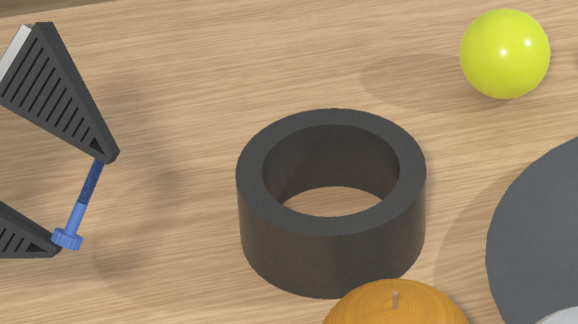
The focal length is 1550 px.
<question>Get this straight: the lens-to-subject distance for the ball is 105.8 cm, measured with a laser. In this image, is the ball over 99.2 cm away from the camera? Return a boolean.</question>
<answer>true</answer>
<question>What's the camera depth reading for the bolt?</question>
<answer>approx. 69.4 cm</answer>
